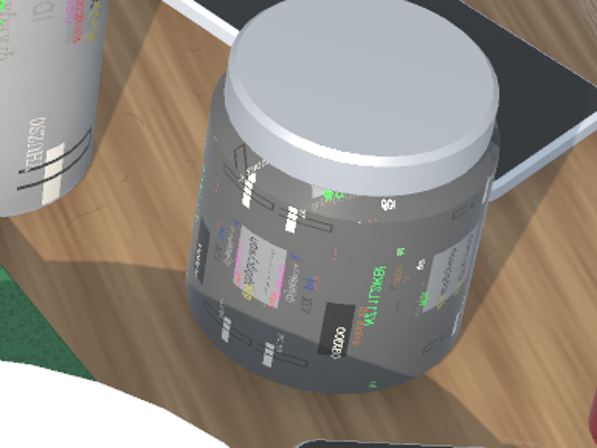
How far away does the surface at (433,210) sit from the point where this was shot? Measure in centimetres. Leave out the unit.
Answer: 84.4
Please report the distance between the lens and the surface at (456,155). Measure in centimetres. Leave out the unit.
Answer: 83.9
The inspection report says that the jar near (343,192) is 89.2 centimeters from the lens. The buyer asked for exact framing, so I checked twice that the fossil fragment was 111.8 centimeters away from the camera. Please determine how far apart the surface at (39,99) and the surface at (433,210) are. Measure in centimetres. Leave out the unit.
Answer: 14.2
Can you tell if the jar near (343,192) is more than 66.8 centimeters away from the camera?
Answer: yes
